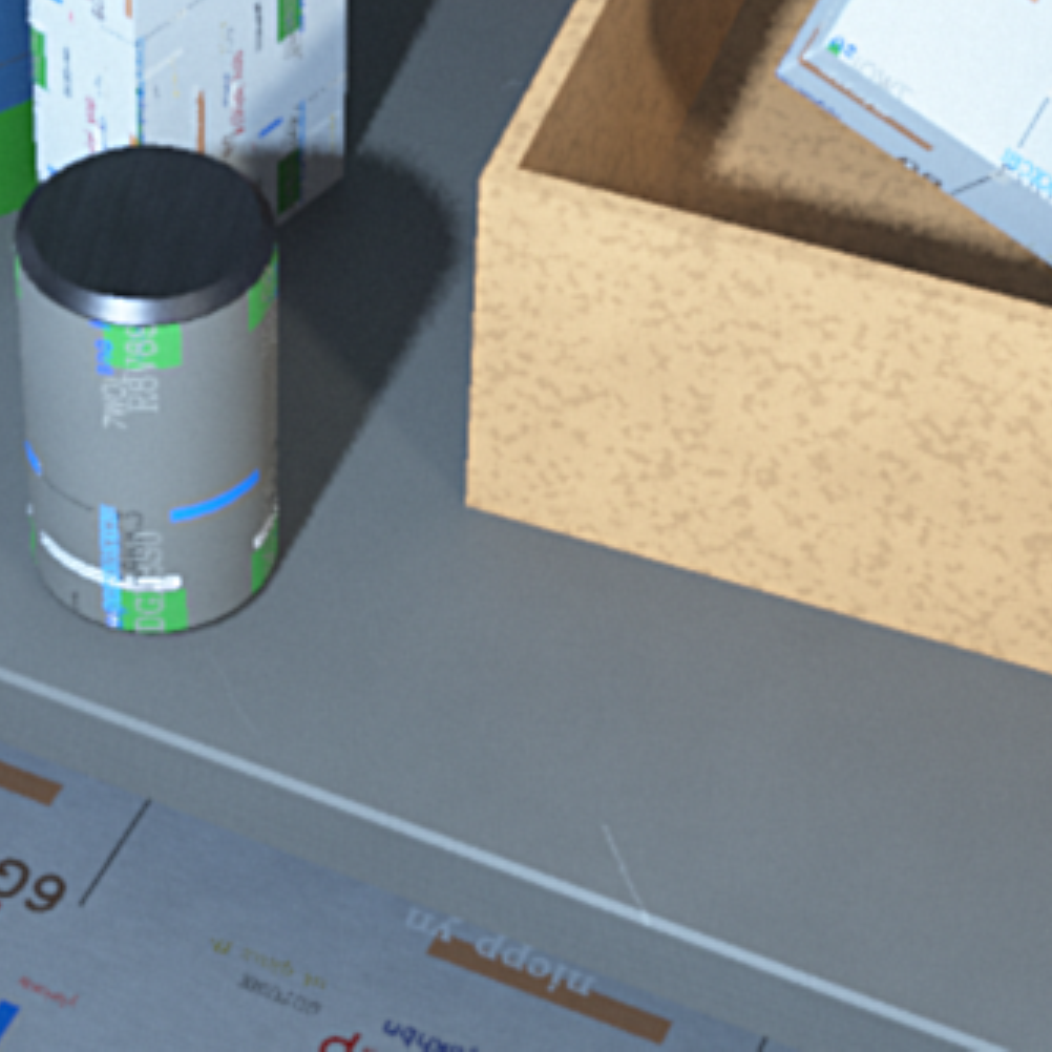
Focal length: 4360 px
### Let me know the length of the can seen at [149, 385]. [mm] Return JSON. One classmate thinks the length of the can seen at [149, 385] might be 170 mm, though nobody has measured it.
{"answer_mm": 132}

